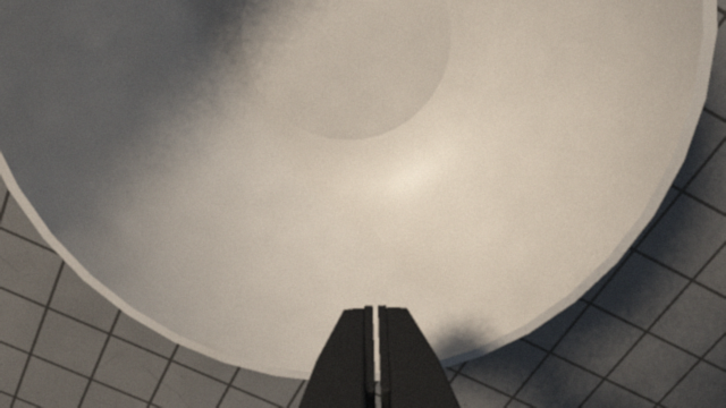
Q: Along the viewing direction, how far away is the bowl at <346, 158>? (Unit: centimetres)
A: The depth is 22.1 centimetres.
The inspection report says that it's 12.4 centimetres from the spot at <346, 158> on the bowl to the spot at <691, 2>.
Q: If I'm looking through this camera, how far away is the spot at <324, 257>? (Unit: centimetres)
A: It's 21.9 centimetres away.
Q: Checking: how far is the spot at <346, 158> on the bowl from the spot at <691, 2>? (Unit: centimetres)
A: I get 12.4 centimetres.
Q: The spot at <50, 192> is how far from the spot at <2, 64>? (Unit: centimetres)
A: It comes to 3.6 centimetres.
